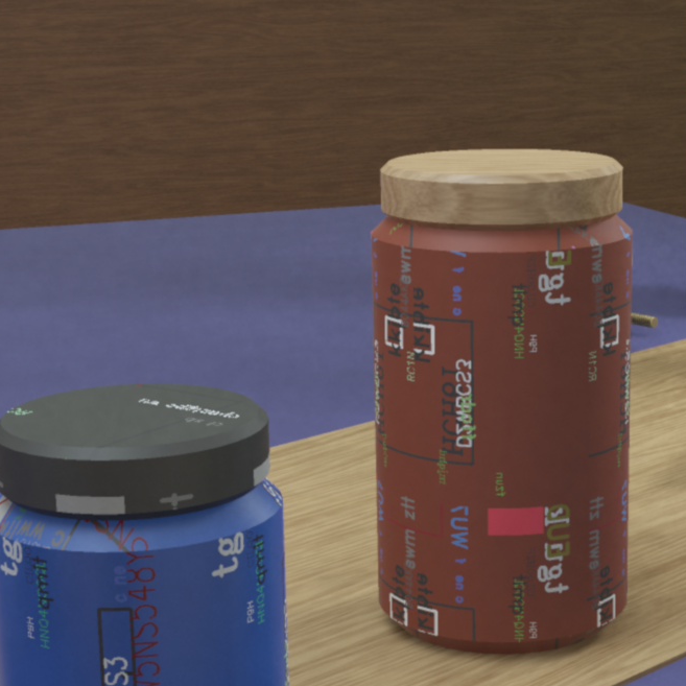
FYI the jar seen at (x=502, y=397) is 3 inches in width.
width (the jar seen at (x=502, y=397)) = 3 inches
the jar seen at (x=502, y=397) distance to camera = 20 inches
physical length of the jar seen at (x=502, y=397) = 6 inches
